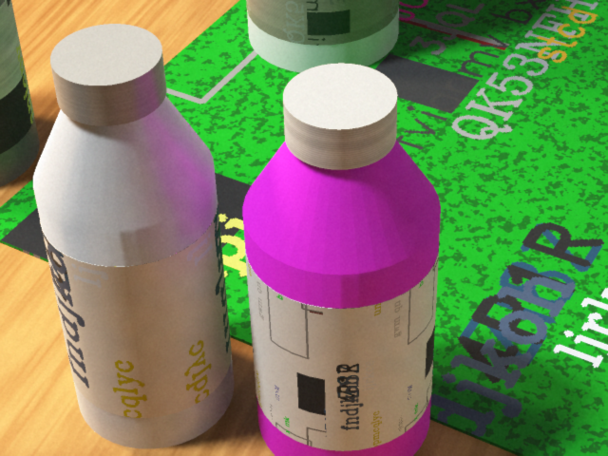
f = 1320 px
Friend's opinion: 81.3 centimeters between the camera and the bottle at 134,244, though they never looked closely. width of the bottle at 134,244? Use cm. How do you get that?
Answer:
Depth ≈ 38.4 cm
Edges: (46, 253), (219, 218)
Apparent span = √((219 − 46)² + (253 − 218)²) = 177 px
Physical span = depth × apparent span / focal length = 38.4 × 177 / 1320 = 5.1 cm
